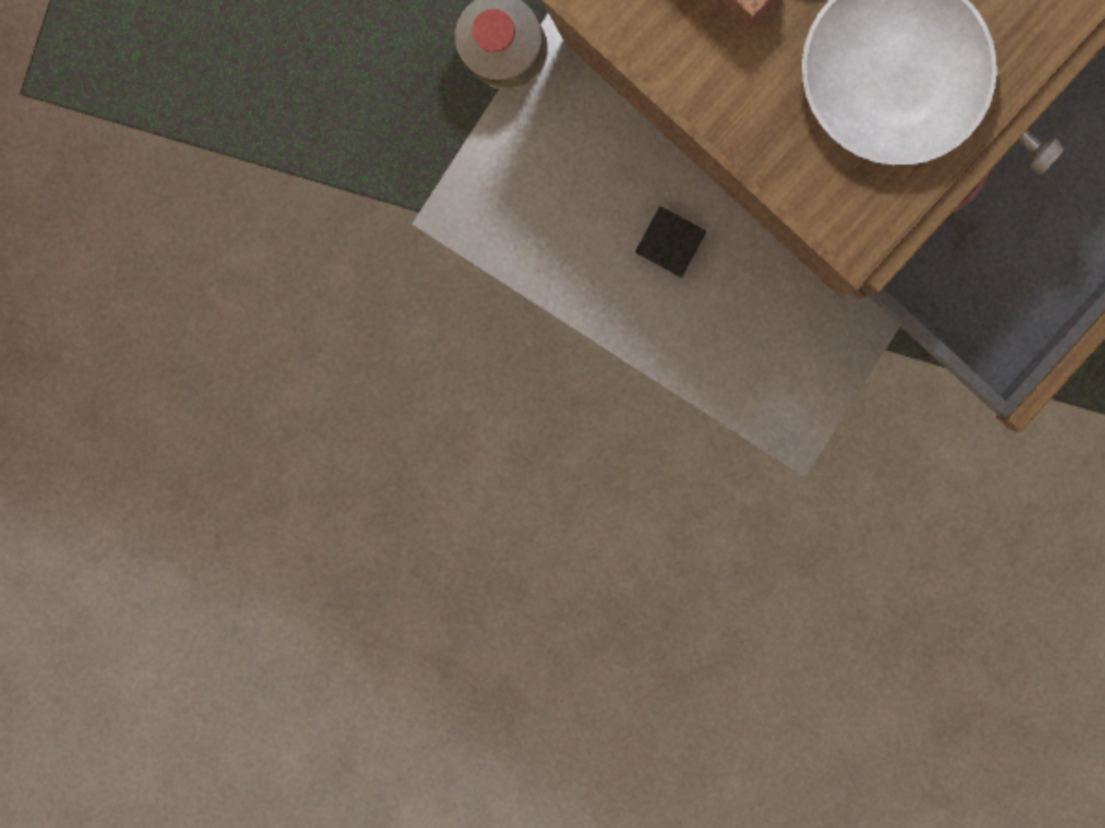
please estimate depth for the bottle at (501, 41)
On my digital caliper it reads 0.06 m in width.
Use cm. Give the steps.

Real size: about 6.0 cm (from the question)
Opposite edges: (468, 64), (535, 19)
Apparent size = sqrt((535 - 468)^2 + (64 - 19)^2) = 81 px
Focal length: about 3020 px
Distance from the camera = focal length * real size / apparent size = 3020 * 6.0 / 81 = 223.7 cm
